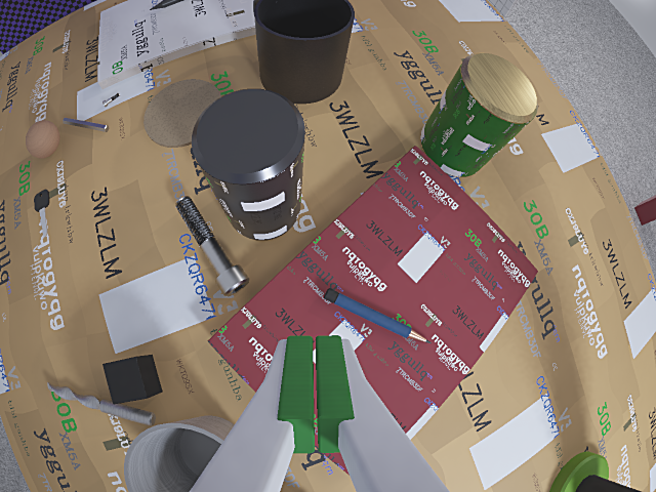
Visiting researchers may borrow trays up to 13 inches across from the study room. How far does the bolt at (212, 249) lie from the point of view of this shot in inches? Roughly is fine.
10
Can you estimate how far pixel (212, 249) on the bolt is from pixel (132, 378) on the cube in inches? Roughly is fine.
5
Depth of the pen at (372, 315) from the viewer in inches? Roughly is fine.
10
